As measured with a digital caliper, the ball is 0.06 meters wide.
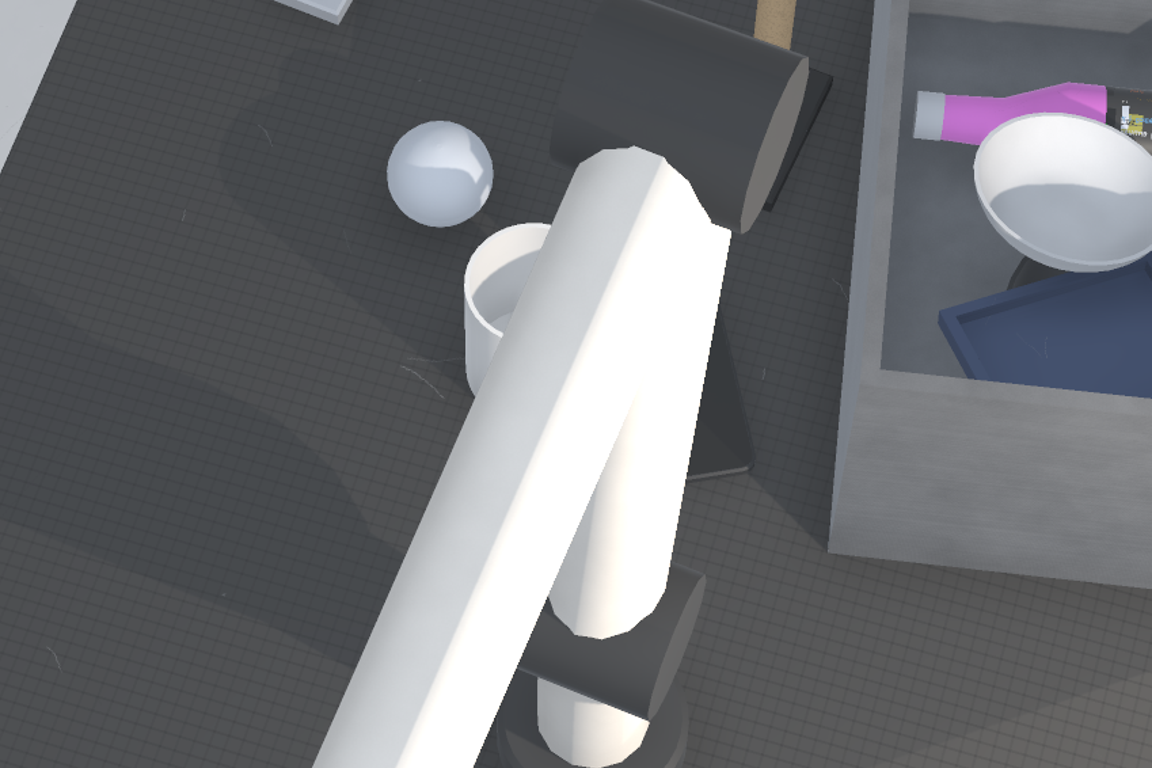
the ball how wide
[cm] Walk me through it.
True span = 6.0 cm (your figure)
Answer: 6.0 cm
